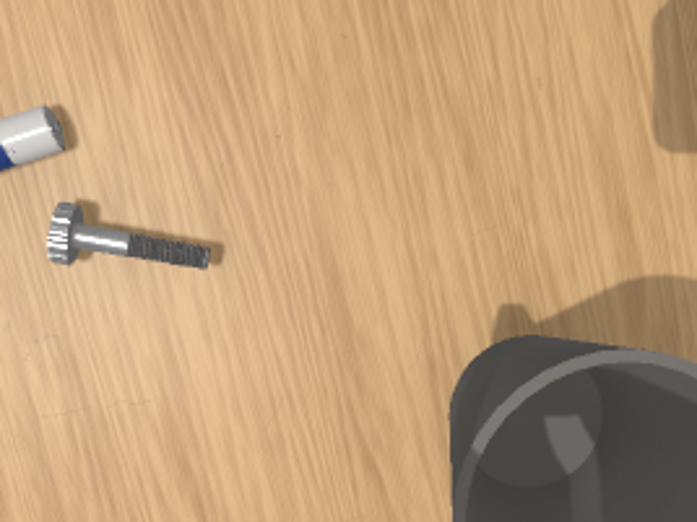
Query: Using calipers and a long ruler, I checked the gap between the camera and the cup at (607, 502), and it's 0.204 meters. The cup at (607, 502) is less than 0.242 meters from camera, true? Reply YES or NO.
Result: YES
